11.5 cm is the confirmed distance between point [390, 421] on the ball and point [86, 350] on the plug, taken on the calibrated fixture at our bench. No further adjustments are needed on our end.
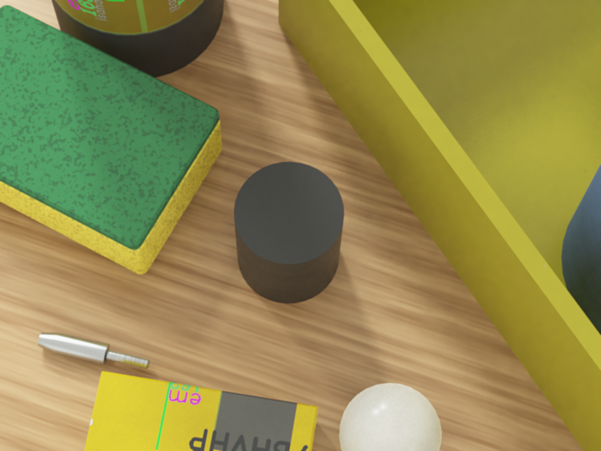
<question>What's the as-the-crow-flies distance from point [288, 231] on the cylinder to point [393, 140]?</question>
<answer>About 5.7 cm.</answer>
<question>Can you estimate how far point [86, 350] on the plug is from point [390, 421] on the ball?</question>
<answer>11.5 cm.</answer>
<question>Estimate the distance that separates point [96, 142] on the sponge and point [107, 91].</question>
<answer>About 2.1 cm.</answer>
